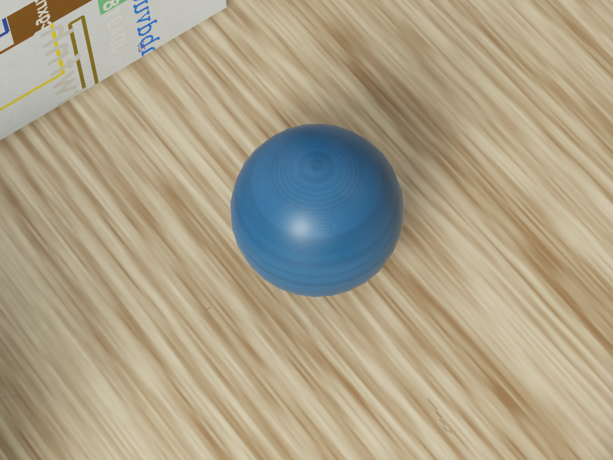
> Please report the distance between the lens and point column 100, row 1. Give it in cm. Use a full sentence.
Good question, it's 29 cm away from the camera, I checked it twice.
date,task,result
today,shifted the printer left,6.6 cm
The z-distance from the camera to point column 100, row 1 is 29 cm.
